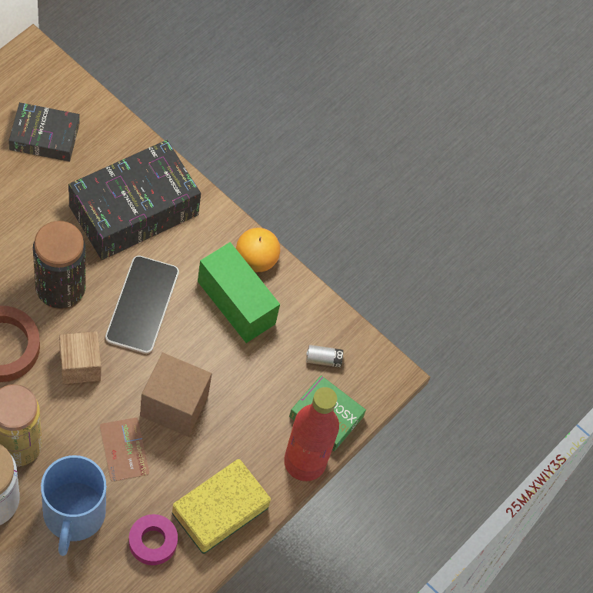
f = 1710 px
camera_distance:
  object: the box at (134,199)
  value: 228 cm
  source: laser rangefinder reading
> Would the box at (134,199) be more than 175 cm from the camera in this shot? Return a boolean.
True
